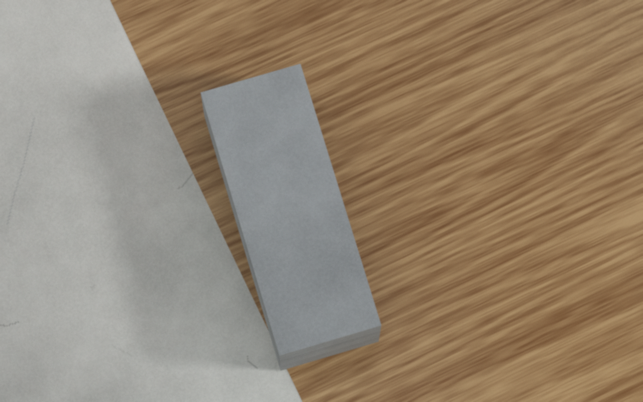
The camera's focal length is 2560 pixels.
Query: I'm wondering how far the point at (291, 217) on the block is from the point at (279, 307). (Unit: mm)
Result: 34 millimeters.
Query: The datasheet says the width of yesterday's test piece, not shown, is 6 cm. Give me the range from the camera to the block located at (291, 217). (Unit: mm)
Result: 936 millimeters.
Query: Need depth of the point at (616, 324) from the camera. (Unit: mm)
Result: 965 millimeters.
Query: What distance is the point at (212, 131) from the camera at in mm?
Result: 943 millimeters.
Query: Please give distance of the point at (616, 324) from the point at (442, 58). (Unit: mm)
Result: 123 millimeters.
